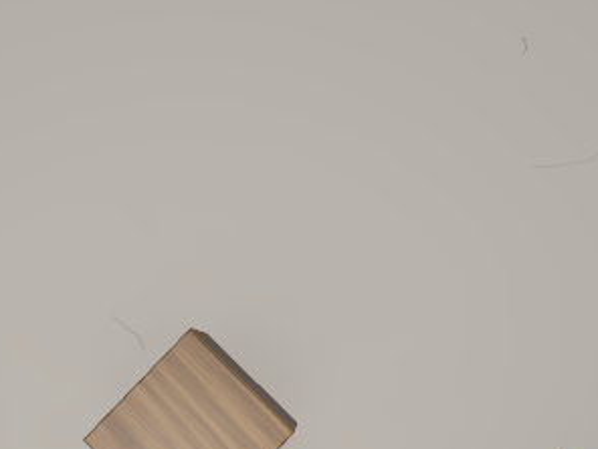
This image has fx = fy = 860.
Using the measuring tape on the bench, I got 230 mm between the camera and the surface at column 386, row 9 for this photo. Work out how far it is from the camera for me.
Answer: 230 mm
